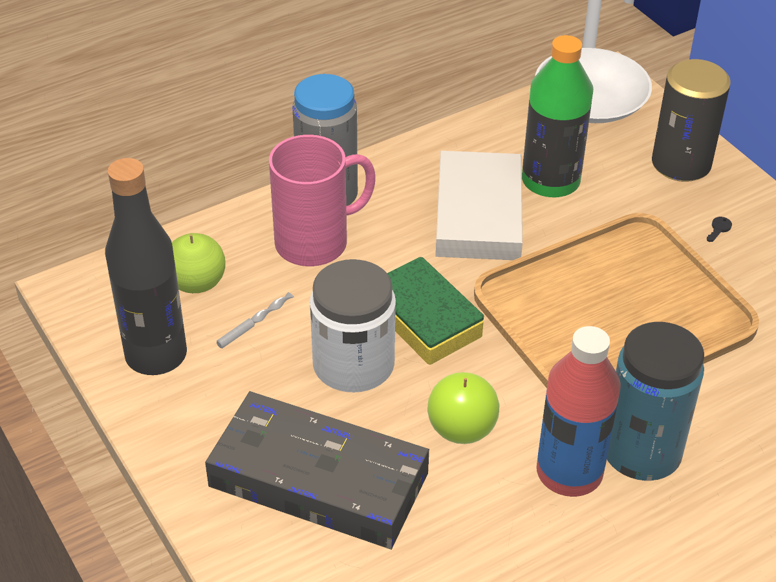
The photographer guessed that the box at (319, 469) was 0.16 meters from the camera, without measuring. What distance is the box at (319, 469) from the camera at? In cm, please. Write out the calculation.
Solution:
Physical size ≈ 9.3 cm
Edges: (299, 517), (333, 418)
Size in pixels = √((333 - 299)² + (517 - 418)²) = 105 px
Focal length ≈ 1400 px
Depth = focal length × physical size / size in pixels = 1400 × 9.3 / 105 = 124.0 cm
